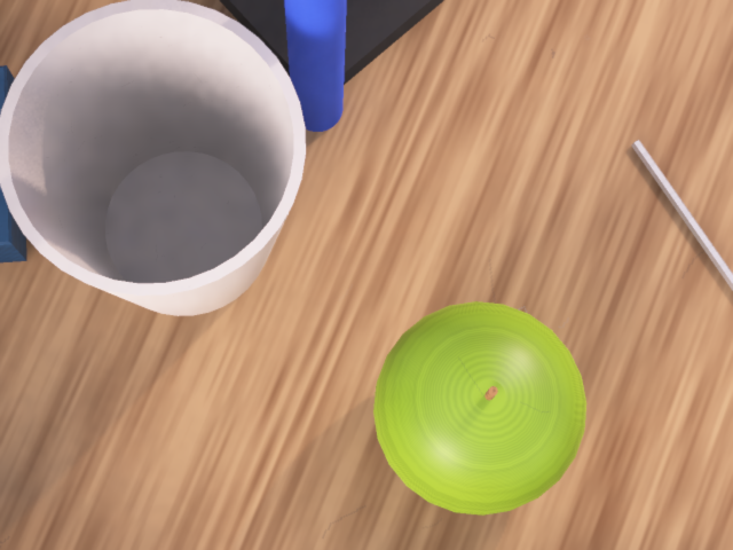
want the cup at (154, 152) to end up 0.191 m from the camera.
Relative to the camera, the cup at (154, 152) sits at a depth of 0.487 m.
